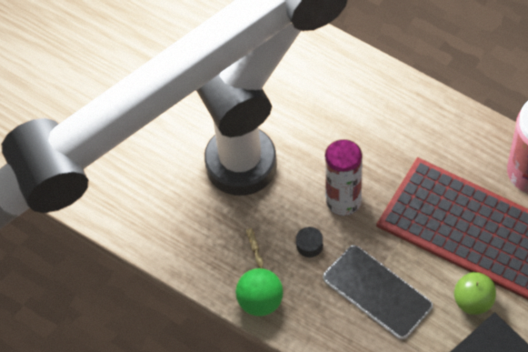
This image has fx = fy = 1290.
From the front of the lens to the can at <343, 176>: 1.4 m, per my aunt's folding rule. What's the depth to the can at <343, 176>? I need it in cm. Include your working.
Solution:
Depth = 140.0 cm (as stated)
There's nothing to calculate: the depth is 140.0 cm.
